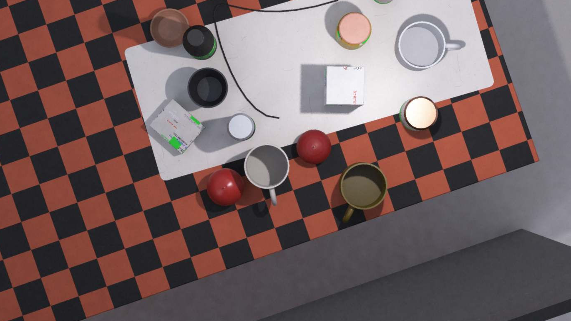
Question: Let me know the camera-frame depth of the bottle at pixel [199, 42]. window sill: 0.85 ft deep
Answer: 9.1 ft

